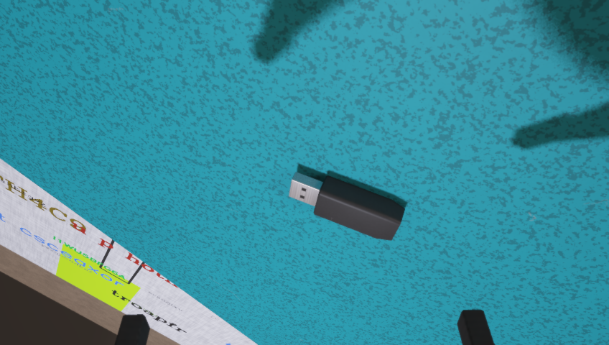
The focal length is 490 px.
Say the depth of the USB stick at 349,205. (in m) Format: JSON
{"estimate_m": 0.186}
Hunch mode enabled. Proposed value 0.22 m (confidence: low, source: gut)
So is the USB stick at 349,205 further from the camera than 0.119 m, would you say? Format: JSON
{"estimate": true}
